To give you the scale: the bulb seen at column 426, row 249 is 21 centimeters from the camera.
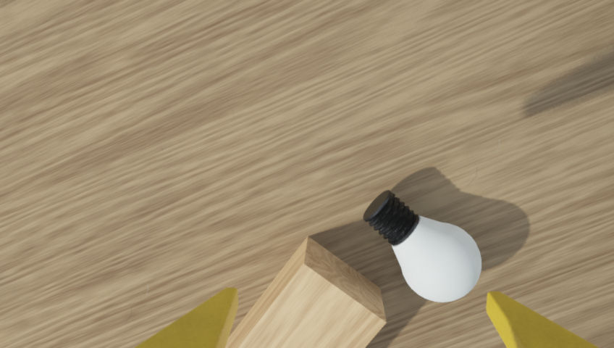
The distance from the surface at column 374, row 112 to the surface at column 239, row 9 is 7 centimeters.
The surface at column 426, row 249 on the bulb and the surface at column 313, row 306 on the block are 5 centimeters apart.
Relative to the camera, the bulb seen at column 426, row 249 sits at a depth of 21 centimeters.
